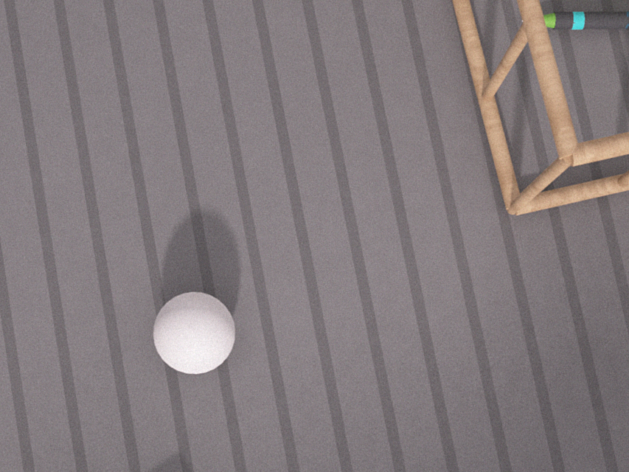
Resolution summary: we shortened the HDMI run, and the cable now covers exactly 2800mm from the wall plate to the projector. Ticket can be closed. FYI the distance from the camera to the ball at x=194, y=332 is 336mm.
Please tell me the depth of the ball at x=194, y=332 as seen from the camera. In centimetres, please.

33.6

